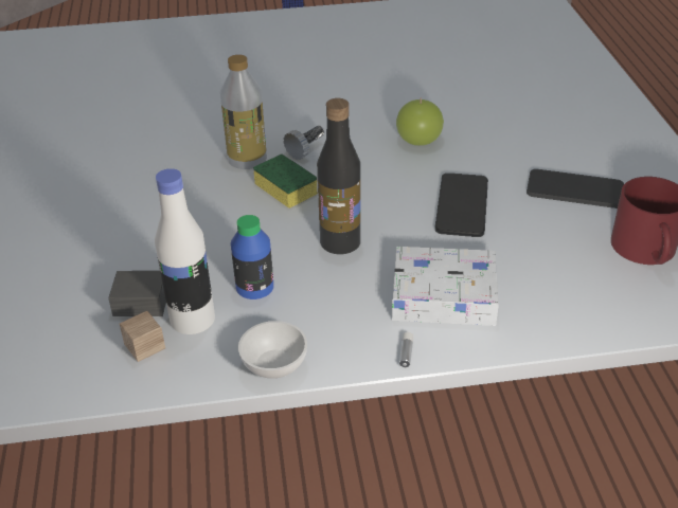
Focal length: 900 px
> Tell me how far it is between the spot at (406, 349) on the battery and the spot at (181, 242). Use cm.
30.8 cm.
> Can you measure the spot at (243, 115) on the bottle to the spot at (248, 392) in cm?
49.4 cm.
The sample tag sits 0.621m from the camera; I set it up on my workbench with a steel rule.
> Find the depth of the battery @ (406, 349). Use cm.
112.8 cm.
